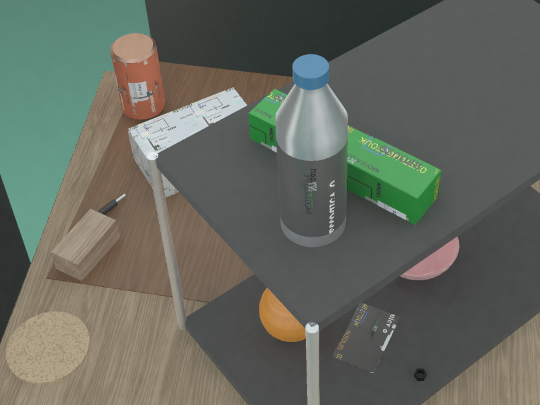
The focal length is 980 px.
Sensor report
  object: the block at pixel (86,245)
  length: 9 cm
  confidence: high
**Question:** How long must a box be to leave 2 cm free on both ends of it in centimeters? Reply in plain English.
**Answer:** Going by the figure you gave, it's 13 cm.

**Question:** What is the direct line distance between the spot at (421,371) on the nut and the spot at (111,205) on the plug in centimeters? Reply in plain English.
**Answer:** Straight line: 48.4 cm.

